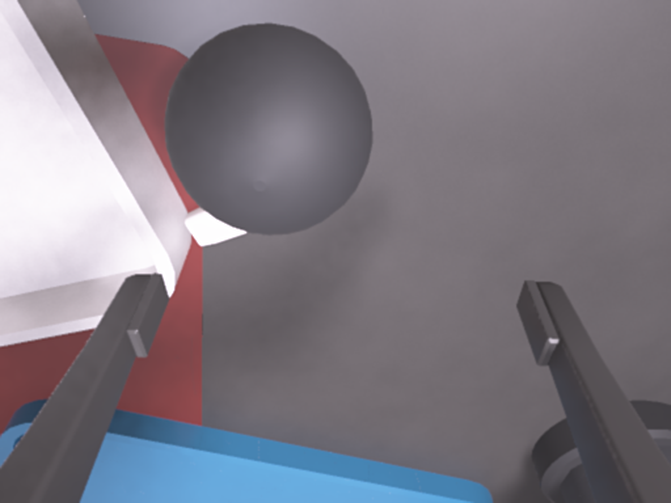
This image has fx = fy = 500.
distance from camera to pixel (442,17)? 147 mm
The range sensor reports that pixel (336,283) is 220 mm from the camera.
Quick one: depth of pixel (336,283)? 220 mm
